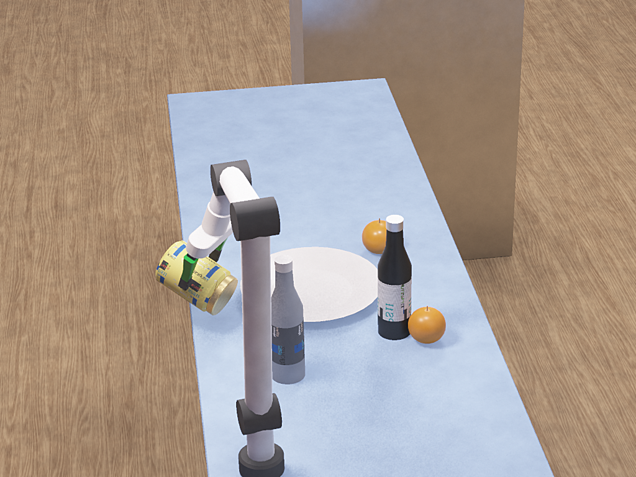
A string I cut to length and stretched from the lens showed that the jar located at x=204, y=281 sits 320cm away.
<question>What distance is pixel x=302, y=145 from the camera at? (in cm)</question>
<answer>407 centimetres</answer>
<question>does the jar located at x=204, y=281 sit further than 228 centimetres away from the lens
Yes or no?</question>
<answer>yes</answer>
